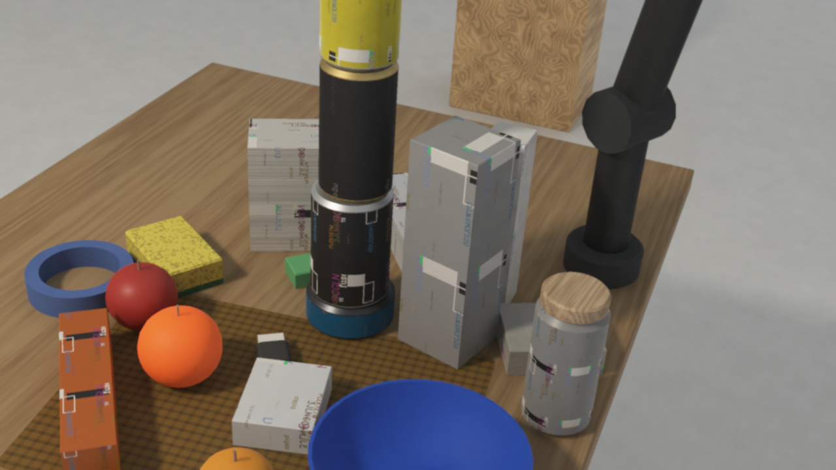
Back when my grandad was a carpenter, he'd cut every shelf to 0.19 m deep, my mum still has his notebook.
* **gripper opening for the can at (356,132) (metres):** 0.065
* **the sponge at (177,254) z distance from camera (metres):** 1.03
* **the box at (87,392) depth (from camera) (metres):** 0.839
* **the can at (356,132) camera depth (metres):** 0.869
